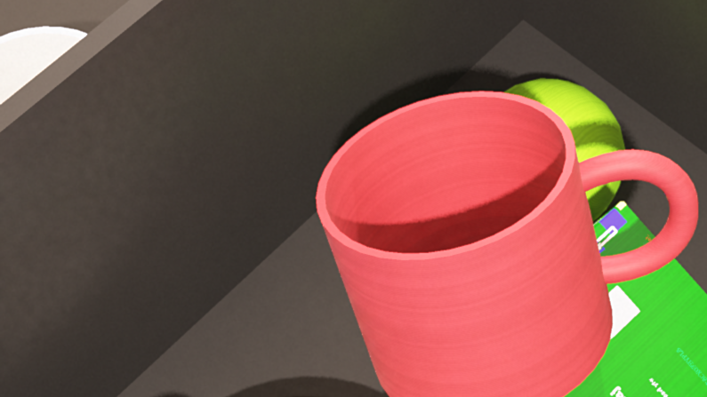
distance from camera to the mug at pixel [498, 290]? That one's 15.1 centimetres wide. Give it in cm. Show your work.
Physical span = 15.1 cm, as given
Endpoints: (350, 302), (690, 179)
Apparent span = sqrt((690 - 350)^2 + (302 - 179)^2) = 362 px
Focal length ≈ 1560 px
Distance from the camera = focal length * physical span / apparent span = 1560 * 15.1 / 362 = 65.1 cm
